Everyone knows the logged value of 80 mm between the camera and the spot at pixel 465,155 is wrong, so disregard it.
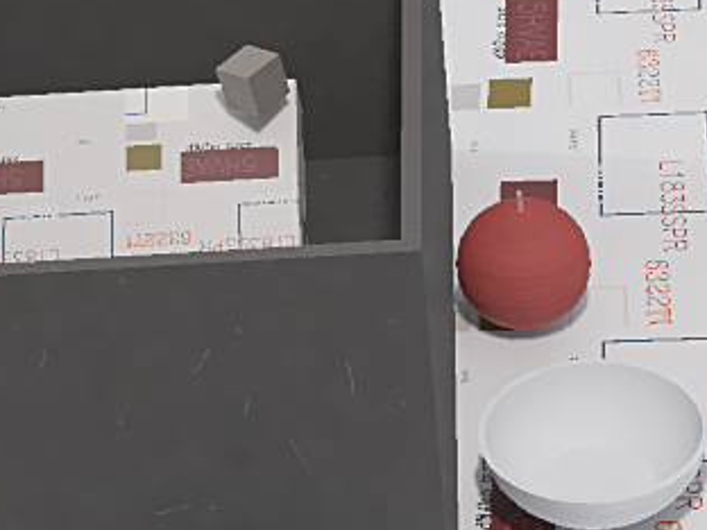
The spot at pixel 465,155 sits 1514 mm from the camera.
